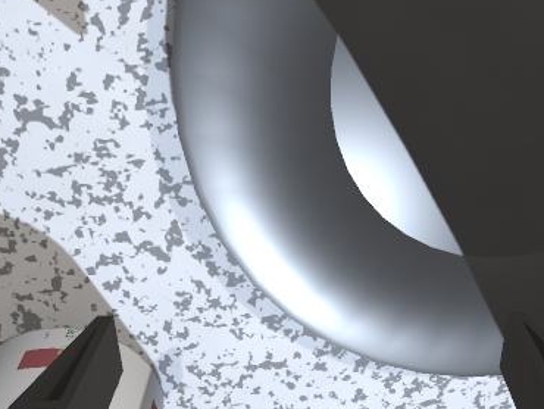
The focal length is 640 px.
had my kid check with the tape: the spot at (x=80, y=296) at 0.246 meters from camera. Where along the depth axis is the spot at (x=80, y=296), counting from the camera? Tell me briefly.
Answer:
That's 0.246 meters.
